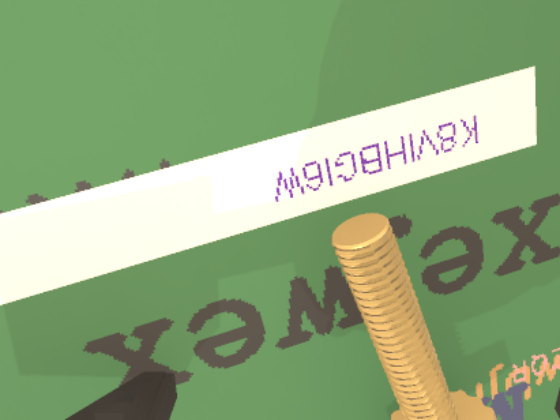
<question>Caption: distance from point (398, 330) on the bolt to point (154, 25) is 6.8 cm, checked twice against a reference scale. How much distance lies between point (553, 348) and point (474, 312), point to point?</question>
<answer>roughly 2.8 cm</answer>
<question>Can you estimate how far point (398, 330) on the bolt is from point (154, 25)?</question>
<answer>6.8 cm</answer>
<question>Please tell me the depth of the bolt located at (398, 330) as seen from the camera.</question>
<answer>roughly 10.6 cm</answer>
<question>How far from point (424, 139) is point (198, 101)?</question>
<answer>roughly 4.5 cm</answer>
